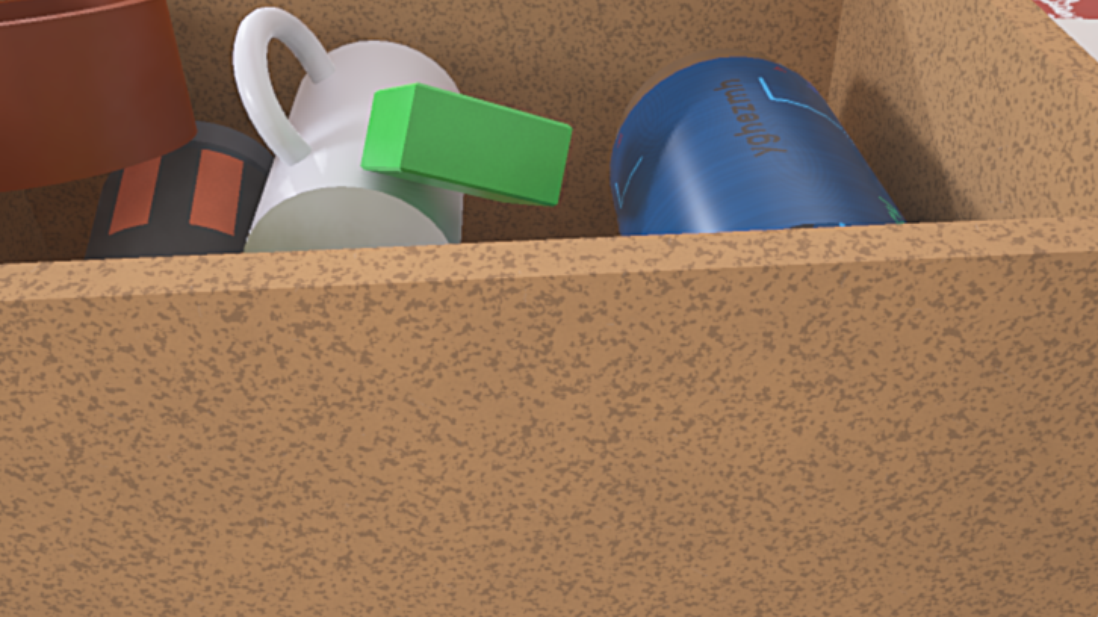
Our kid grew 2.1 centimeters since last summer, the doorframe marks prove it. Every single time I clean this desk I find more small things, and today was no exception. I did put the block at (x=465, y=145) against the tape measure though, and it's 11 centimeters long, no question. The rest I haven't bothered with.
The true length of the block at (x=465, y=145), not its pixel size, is 11 centimeters.
